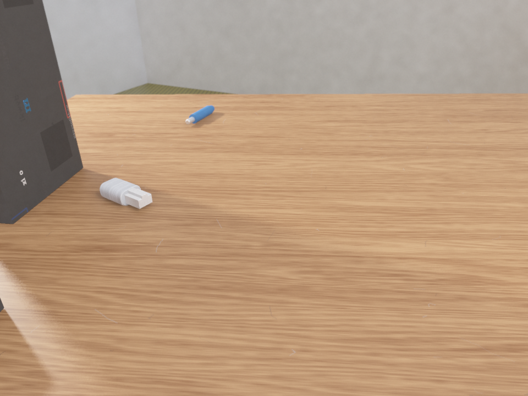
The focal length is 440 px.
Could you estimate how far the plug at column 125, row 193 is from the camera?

305 millimeters or so.

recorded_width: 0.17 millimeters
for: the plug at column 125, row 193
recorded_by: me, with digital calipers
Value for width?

I think there's been a mix-up: it looks like 17 millimeters, not 0.17 millimeters.

